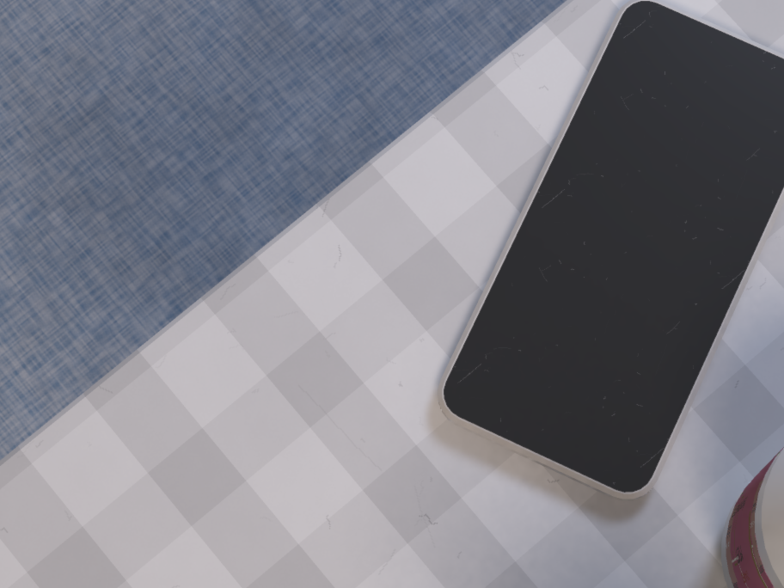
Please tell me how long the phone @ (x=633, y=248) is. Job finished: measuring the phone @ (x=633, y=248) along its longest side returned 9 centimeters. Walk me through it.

Physical span = 9.0 cm (your figure)
Answer: 9.0 cm
